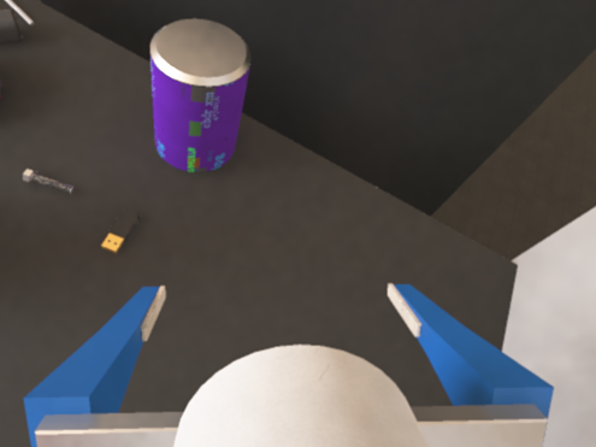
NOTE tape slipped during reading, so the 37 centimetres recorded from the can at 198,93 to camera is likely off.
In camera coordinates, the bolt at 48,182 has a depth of 32 centimetres.
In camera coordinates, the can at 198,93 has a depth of 29 centimetres.
